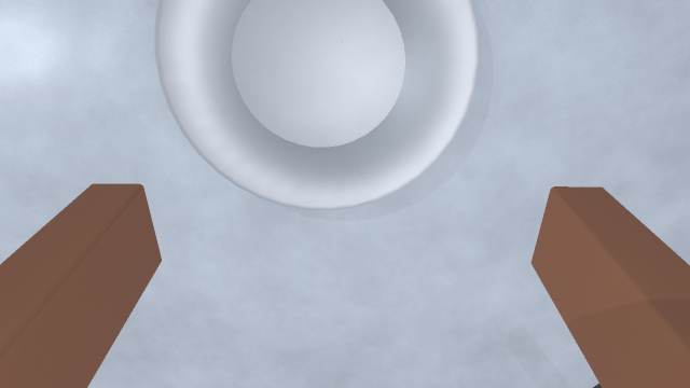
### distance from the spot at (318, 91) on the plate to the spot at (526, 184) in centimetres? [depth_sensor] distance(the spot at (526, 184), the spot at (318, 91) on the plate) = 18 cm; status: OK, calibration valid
18 cm

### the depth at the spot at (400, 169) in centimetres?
about 33.1 cm

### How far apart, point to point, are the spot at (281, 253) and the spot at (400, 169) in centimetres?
about 13.4 cm

